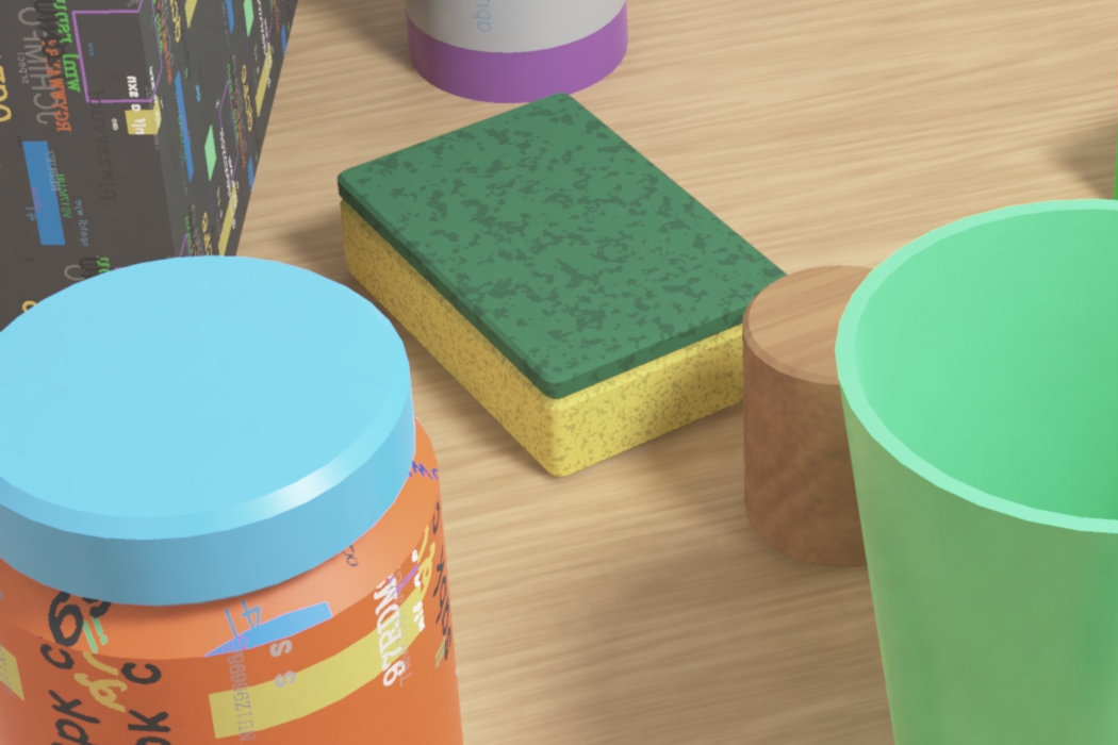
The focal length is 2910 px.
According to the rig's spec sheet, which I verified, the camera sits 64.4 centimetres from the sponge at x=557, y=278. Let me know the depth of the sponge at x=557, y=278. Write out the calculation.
Depth ~ 64.4 cm (from the question)
No estimate is needed, so the answer is 64.4 cm.
